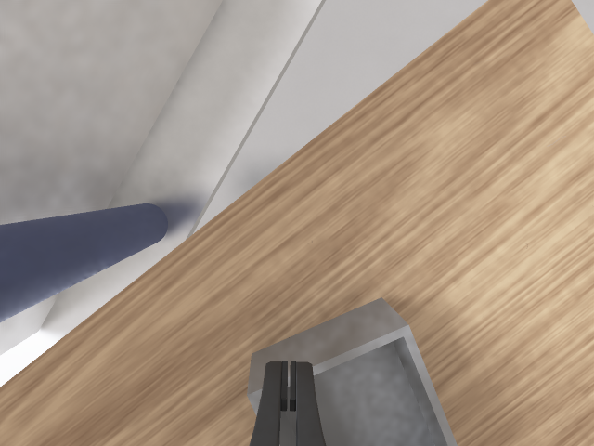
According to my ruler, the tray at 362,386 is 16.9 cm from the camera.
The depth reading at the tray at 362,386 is 16.9 cm.
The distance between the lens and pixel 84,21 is 36.6 cm.
